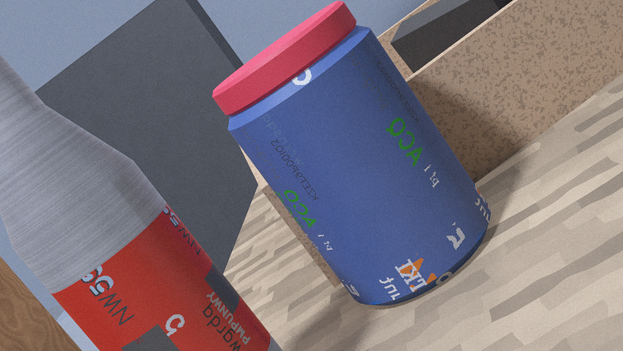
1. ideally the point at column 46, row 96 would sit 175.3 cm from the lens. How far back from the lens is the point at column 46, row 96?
264.8 cm
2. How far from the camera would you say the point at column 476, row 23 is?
51.5 cm
